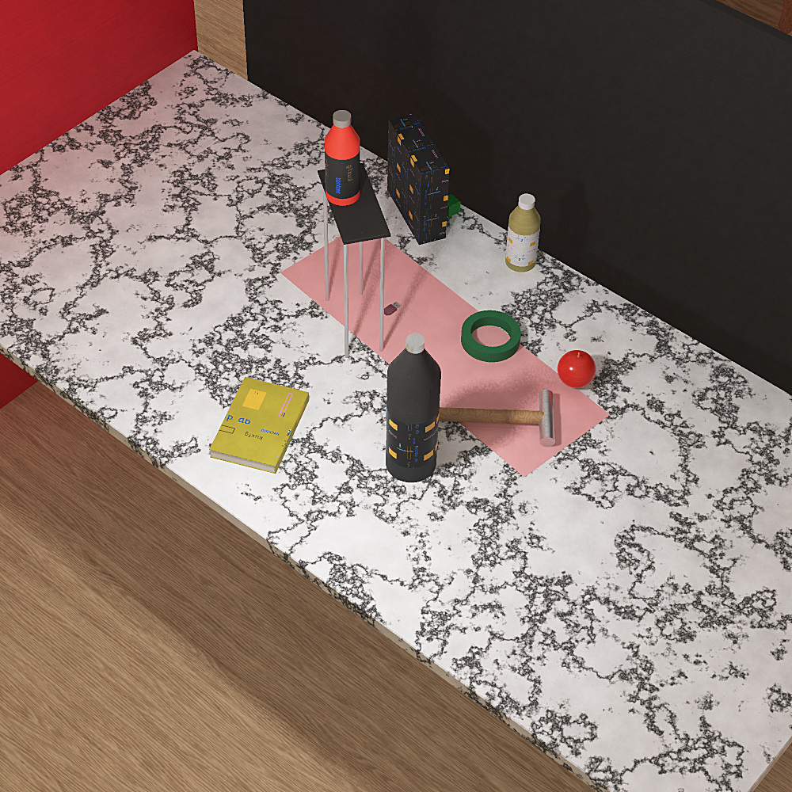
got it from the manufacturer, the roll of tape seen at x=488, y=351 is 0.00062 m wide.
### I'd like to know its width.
That 0.00062 m doesn't fit this picture. I'd estimate 0.11 m.

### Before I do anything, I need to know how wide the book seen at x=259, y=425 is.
Close to 0.13 m.

